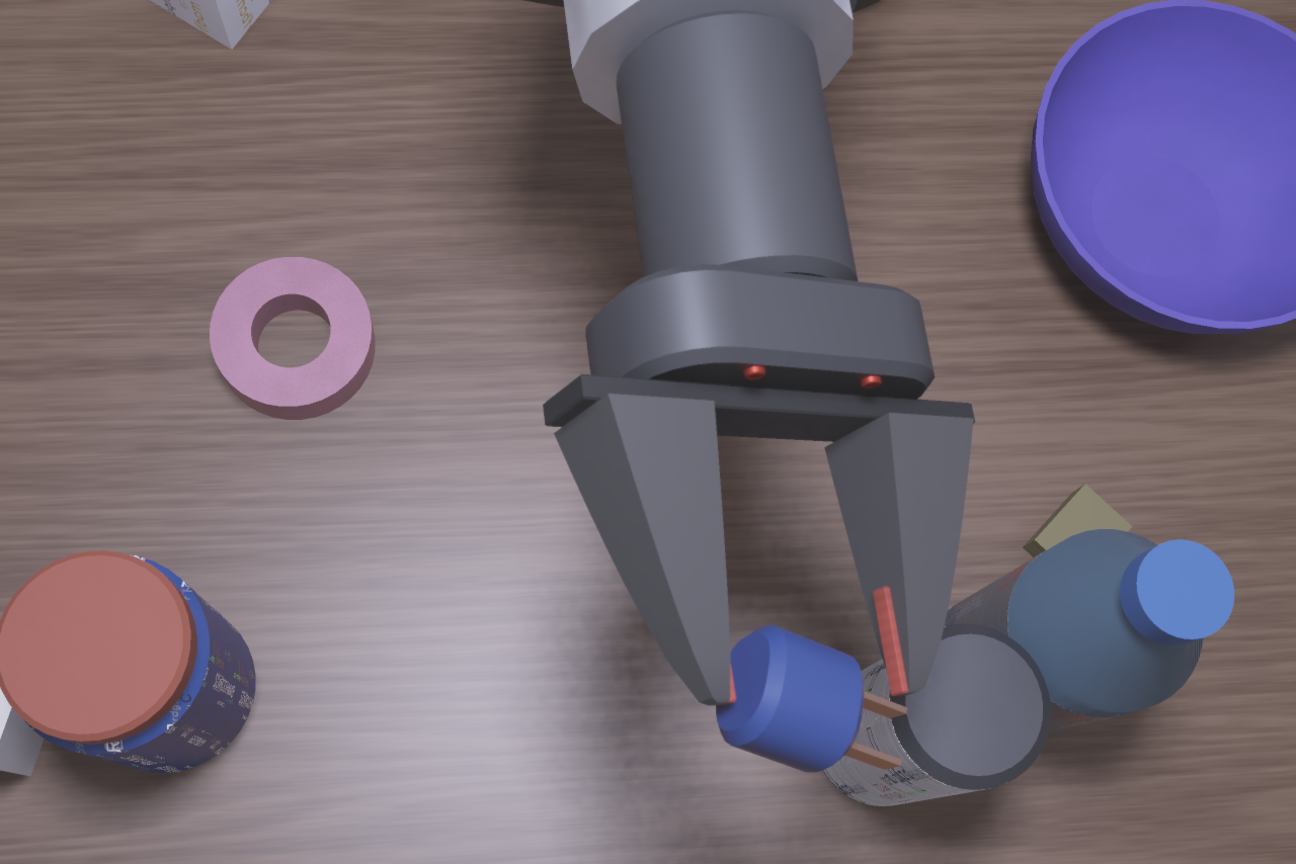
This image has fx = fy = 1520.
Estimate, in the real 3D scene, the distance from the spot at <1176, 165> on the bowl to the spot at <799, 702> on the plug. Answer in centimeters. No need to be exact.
Around 45cm, point to point.
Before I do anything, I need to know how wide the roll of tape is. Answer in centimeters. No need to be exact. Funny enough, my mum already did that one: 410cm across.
Roughly 6cm. The 410cm figure must have the wrong number or unit.
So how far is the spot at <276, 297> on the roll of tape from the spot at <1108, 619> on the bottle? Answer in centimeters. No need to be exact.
I'd say 35cm.
